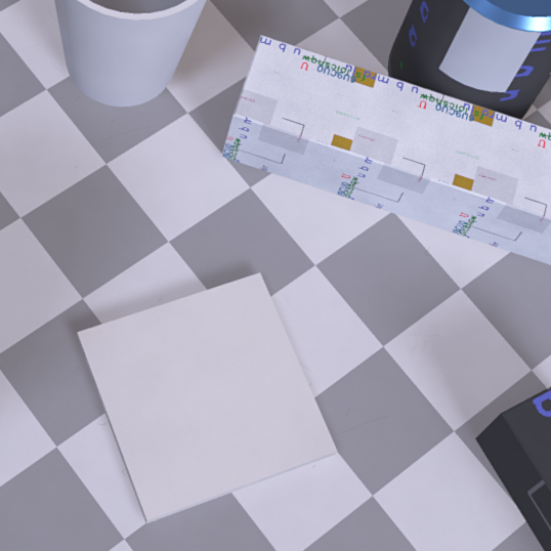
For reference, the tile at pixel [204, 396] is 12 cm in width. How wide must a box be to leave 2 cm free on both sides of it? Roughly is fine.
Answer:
16 cm
